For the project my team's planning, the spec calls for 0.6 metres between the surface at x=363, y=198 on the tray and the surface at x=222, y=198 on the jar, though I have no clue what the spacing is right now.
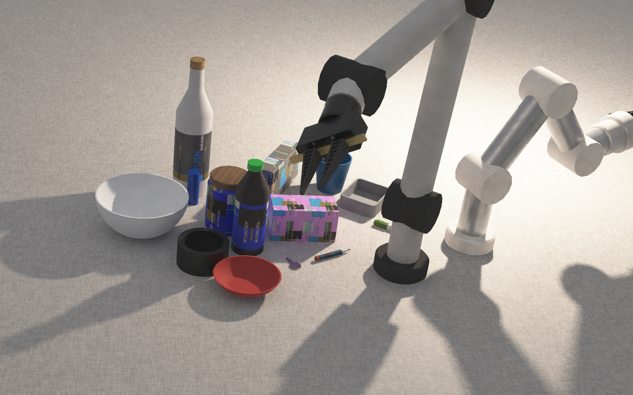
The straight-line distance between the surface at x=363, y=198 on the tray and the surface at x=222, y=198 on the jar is 0.38 metres.
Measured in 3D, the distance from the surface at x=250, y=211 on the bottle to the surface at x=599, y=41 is 1.93 metres.
